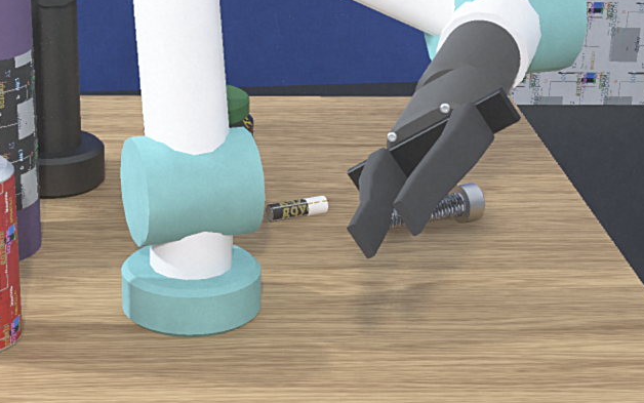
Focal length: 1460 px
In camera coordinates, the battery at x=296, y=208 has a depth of 1167 mm.
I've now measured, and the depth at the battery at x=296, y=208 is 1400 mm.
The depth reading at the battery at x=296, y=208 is 1400 mm.
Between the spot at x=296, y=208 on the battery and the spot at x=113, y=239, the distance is 180 mm.
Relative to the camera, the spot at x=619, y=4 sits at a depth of 4344 mm.
